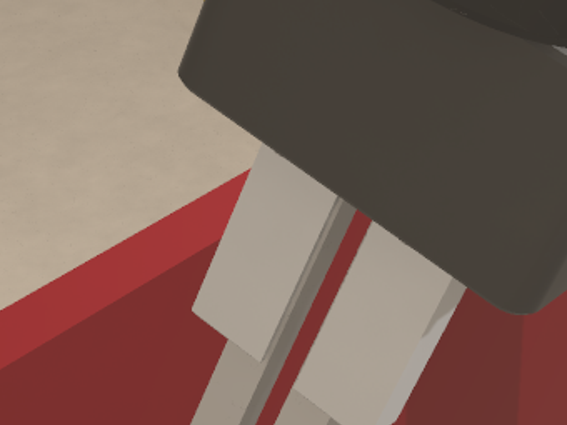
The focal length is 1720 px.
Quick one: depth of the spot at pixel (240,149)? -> 2.766 m
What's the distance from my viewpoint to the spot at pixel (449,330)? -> 0.624 m
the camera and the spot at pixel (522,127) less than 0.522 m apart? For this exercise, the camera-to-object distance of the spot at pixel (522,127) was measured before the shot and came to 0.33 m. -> yes
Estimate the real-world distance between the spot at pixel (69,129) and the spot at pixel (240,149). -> 0.289 m
